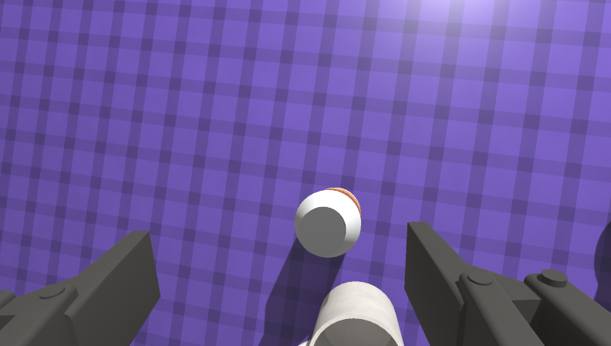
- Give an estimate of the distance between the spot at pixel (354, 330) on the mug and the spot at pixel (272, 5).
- 0.334 m
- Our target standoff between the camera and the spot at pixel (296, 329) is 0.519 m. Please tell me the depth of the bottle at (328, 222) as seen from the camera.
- 0.223 m
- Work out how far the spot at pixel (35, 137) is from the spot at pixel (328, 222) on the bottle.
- 0.377 m
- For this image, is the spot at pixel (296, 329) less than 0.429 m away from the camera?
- yes
